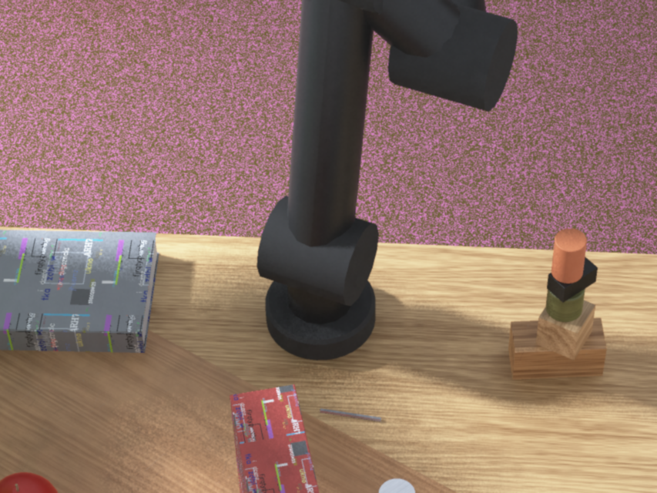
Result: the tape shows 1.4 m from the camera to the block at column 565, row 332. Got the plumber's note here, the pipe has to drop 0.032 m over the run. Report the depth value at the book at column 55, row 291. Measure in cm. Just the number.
149
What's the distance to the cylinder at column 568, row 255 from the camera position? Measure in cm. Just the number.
134
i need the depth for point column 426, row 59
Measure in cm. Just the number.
130
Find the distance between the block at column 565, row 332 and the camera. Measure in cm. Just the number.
140
